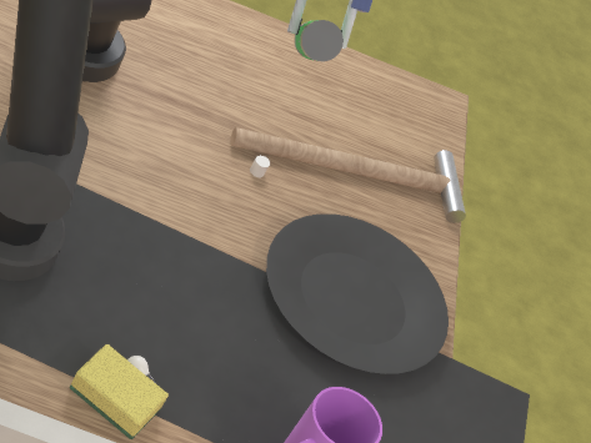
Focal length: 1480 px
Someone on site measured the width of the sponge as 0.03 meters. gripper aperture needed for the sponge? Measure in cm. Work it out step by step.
Real size = 3.0 cm, as given
So the width is 3.0 cm.
